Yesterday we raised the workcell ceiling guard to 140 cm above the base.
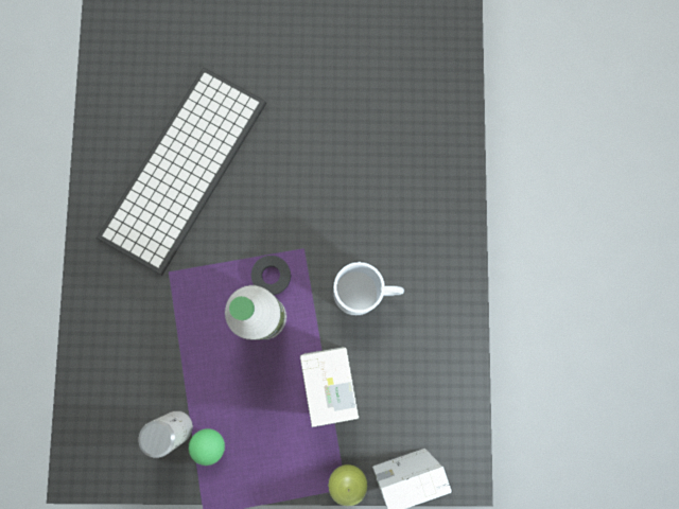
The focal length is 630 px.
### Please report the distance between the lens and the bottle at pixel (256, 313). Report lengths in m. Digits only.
0.826

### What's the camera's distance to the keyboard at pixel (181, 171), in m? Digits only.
1.1

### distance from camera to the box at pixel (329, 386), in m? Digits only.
0.915

